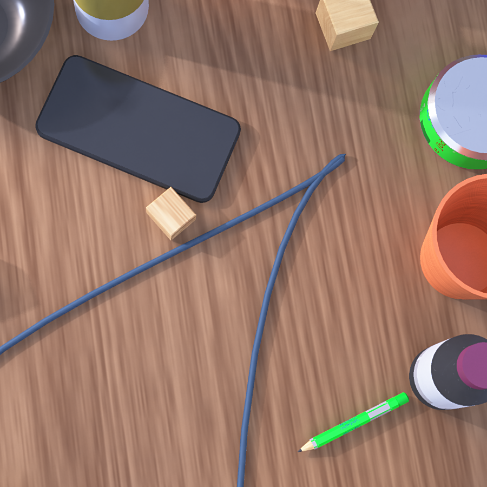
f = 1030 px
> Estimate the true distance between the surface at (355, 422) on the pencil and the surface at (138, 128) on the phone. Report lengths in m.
0.279 metres
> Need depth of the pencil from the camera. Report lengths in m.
0.765 metres
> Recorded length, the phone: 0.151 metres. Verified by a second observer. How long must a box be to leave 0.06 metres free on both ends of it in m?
0.271 metres
